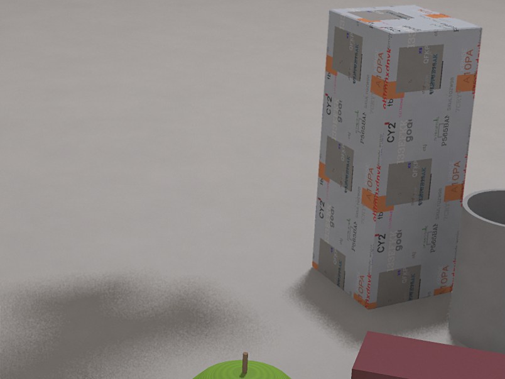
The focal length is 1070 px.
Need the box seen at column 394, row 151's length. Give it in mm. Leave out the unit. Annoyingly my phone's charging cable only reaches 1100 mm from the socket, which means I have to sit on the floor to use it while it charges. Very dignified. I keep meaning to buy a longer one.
206
